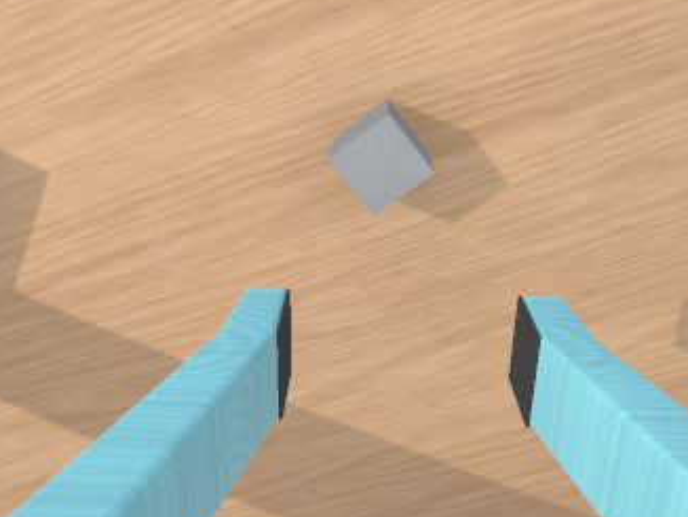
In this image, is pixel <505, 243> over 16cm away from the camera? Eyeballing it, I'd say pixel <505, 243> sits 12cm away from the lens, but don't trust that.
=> yes
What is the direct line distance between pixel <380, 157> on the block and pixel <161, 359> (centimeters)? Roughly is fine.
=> roughly 15cm
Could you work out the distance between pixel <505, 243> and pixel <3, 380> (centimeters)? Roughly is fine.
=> Roughly 25cm.
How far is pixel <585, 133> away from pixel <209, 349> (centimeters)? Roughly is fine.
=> About 20cm, straight-line.
